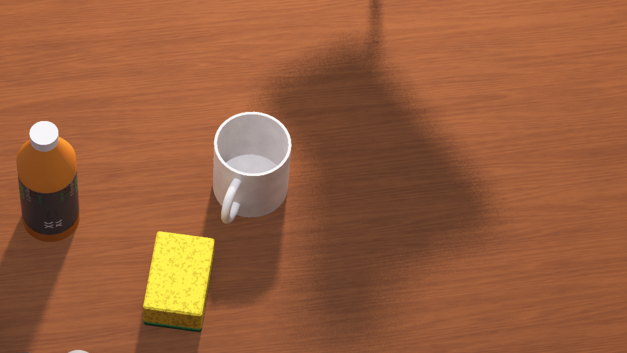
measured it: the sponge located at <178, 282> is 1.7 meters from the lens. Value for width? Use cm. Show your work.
Distance from the camera = 170.0 cm (from the question)
Endpoints: (149, 276), (208, 286)
Size in pixels = sqrt((208 - 149)^2 + (286 - 276)^2) = 60 px
Focal length ≈ 2190 px
Actual size = distance from the camera * size in pixels / focal length = 170.0 * 60 / 2190 = 4.7 cm
